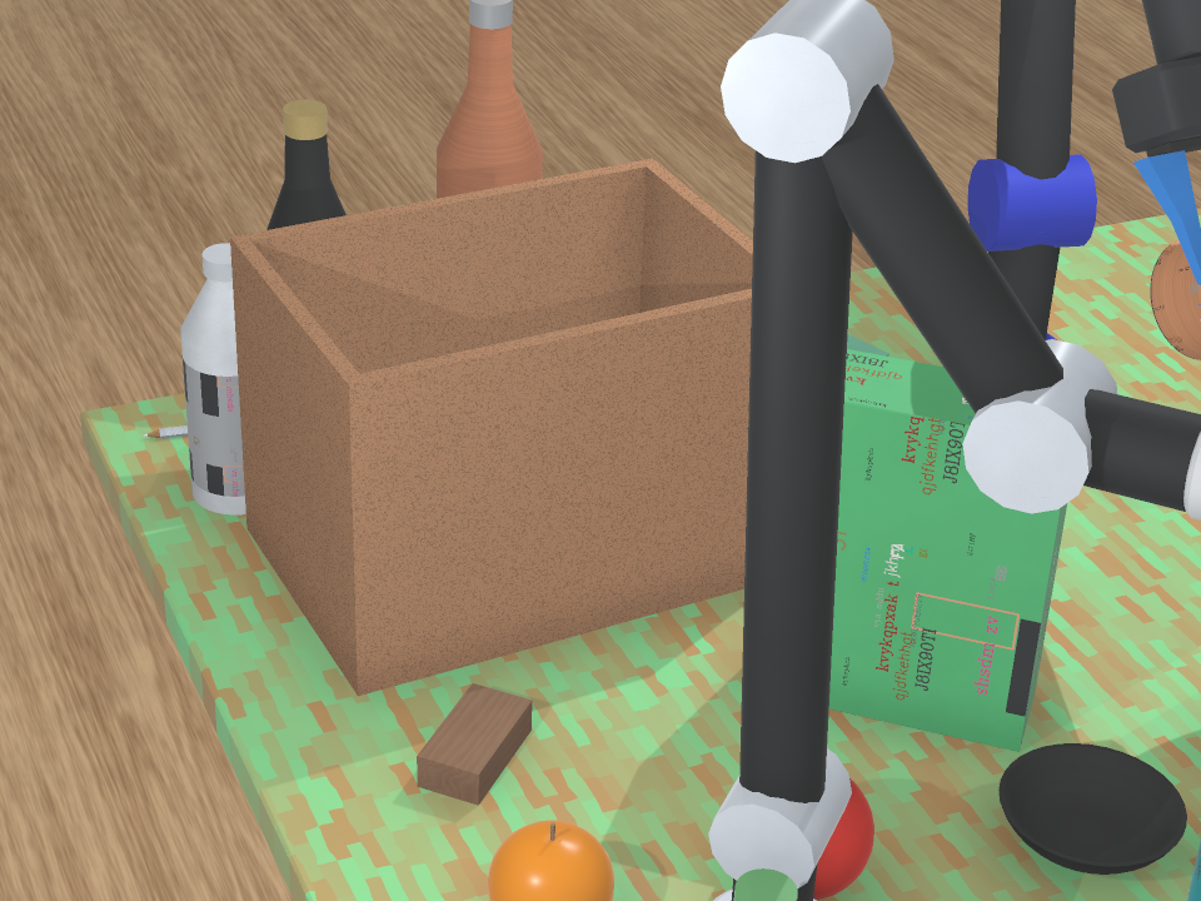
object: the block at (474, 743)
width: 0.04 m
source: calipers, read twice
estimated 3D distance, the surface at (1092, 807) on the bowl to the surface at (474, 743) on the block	0.32 m
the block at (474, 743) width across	0.04 m
